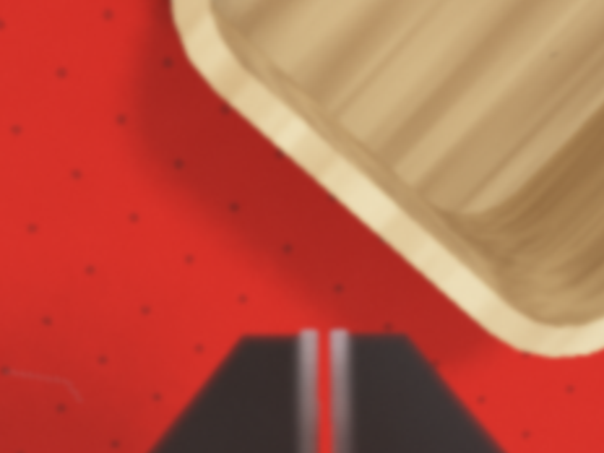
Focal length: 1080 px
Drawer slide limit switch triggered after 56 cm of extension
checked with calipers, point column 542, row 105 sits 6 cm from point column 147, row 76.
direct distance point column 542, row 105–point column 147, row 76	6 cm.
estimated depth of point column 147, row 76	15.9 cm.
